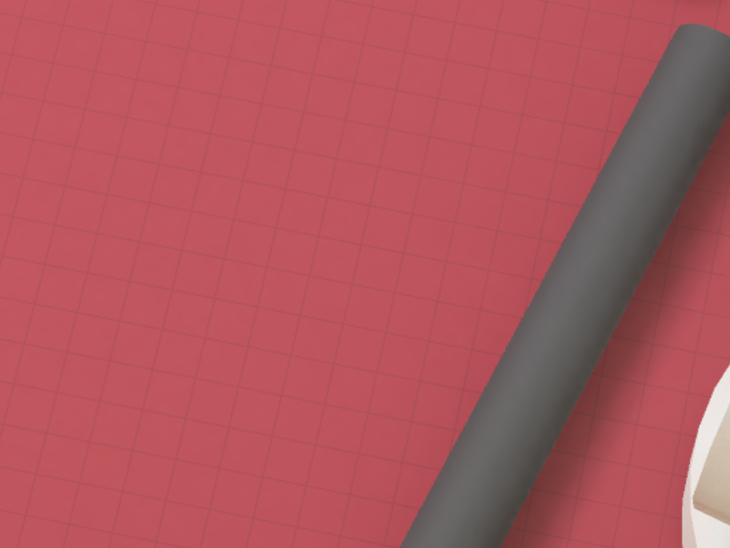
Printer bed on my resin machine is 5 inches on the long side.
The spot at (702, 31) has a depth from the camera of 45.3 inches.
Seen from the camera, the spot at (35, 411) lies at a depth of 44.5 inches.
